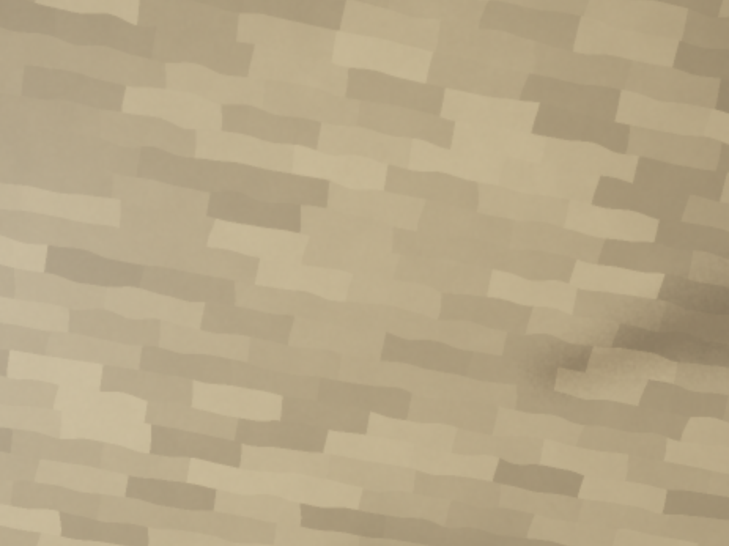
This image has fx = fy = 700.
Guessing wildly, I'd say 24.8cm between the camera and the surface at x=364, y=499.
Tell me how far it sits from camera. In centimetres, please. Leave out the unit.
24.6

